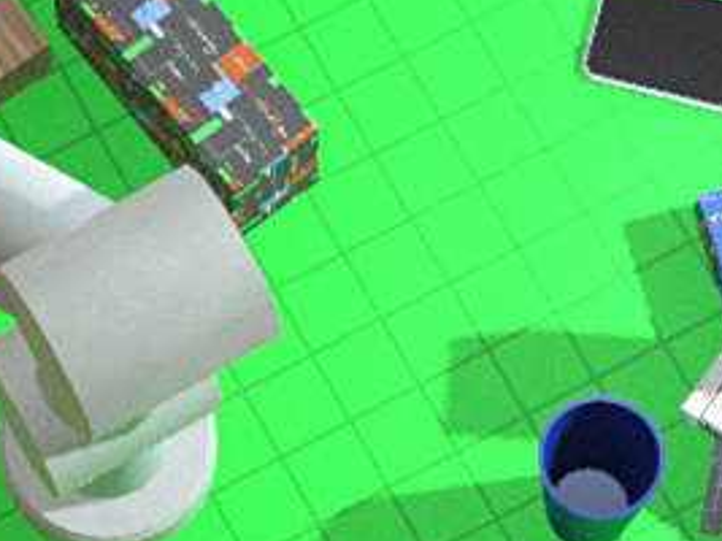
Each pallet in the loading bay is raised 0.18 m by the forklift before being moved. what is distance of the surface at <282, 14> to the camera 2.58 m
